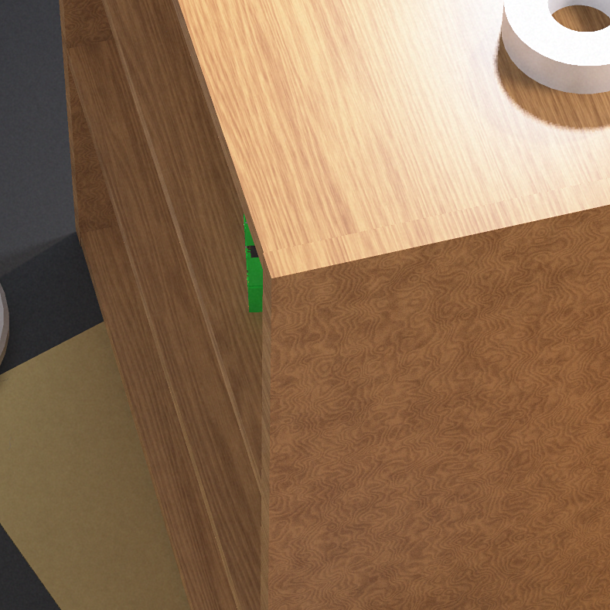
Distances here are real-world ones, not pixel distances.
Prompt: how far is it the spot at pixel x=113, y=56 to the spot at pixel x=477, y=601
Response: 0.44 metres

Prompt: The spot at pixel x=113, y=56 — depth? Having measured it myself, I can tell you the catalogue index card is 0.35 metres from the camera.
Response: 1.87 metres

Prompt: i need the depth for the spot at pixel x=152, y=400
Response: 1.95 metres

